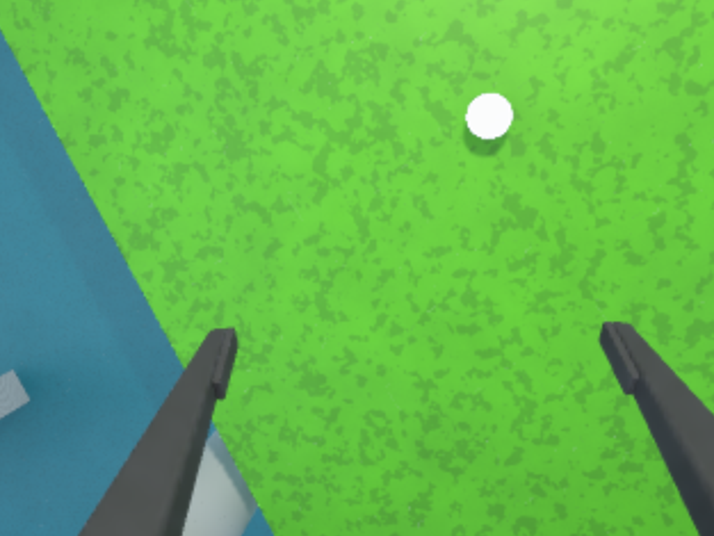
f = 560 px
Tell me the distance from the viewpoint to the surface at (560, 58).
35.5 centimetres
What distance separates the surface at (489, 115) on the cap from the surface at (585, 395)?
20.9 centimetres
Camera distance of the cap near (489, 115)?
35.6 centimetres
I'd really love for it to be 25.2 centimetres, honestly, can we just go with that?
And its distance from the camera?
35.6 centimetres
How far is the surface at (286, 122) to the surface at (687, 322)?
30.8 centimetres
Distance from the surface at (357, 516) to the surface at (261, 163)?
28.9 centimetres
